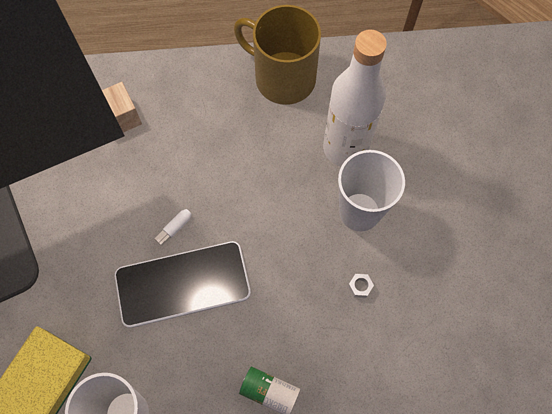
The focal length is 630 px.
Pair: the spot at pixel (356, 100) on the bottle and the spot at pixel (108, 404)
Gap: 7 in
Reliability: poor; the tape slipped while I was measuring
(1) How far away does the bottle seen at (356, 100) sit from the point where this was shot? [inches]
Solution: I'd say 26 in.
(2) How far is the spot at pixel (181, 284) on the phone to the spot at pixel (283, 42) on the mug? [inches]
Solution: approx 14 in
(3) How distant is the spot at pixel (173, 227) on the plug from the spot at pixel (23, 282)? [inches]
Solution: 7 in or so.
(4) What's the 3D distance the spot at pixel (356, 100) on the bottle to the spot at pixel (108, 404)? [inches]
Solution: ~17 in
